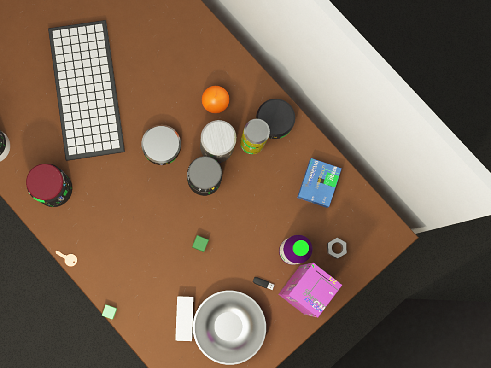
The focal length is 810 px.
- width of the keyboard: 13 cm
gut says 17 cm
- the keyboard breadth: 13 cm
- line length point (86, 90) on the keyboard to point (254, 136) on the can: 40 cm
